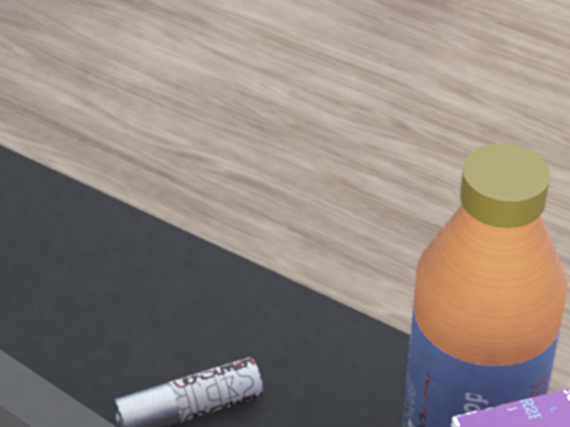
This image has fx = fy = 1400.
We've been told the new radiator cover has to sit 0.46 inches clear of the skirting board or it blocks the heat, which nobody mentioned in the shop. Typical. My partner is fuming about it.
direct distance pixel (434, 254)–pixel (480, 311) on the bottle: 1 inch.
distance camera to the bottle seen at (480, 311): 20 inches.
